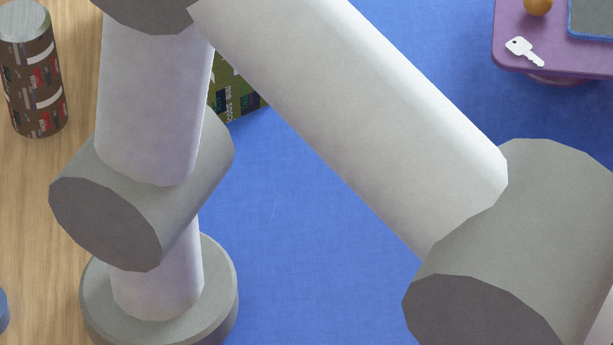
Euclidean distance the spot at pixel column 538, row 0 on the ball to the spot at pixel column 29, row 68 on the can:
18 inches
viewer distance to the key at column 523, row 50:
55.6 inches
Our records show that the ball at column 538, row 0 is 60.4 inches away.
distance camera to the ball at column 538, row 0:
60.4 inches
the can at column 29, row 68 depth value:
59.1 inches
